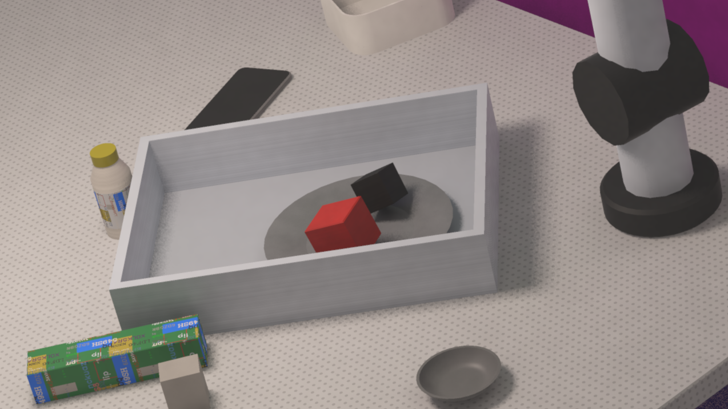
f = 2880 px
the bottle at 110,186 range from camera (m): 3.2
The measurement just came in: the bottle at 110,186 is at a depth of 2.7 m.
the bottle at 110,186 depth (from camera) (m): 2.7
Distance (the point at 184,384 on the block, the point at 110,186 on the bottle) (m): 0.3
